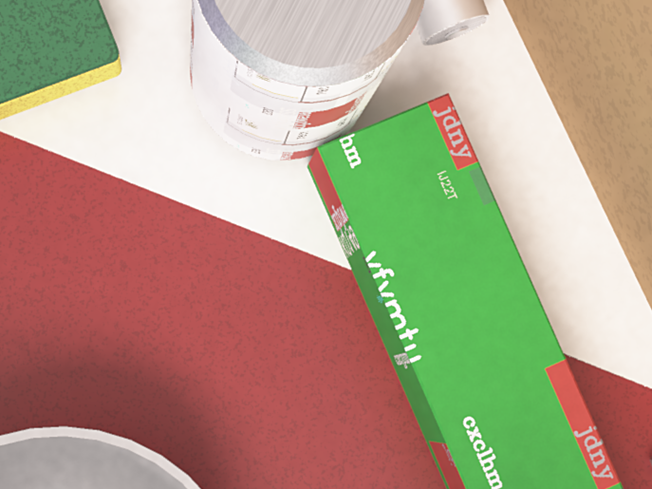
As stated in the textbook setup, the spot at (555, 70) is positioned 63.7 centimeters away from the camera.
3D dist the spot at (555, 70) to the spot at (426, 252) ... 11.7 centimeters
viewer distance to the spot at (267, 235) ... 63.6 centimeters
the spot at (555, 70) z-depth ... 63.7 centimeters
